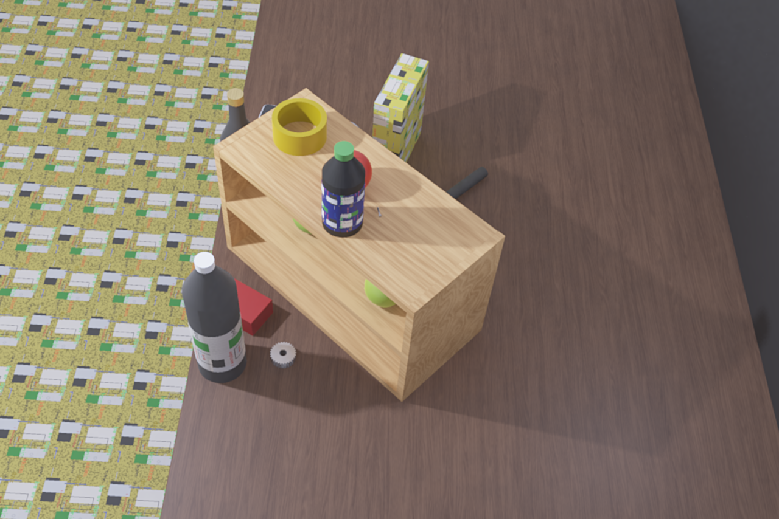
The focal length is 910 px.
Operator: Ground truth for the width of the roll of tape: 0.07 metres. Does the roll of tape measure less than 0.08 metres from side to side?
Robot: Yes.
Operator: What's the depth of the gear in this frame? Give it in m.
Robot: Depth: 1.25 metres.
